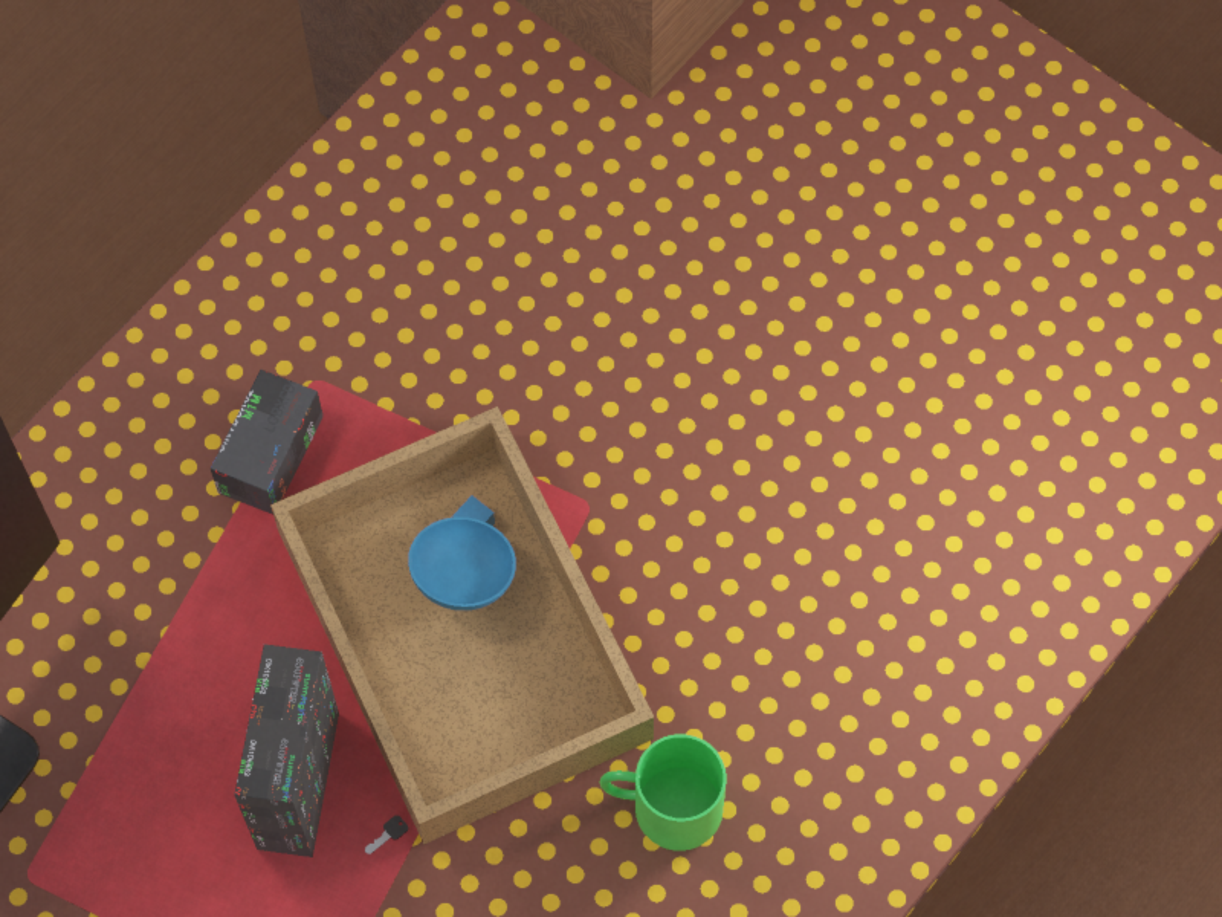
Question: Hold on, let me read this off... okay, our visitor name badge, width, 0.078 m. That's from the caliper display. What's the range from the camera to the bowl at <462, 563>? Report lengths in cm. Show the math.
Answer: Real size ≈ 11.0 cm
Edge pixels: (410, 546), (510, 580)
Size in the image = √((510 − 410)² + (580 − 546)²) = 106 px
Focal length ≈ 3050 px
Distance = focal length × real size / size in the image = 3050 × 11.0 / 106 = 316.5 cm
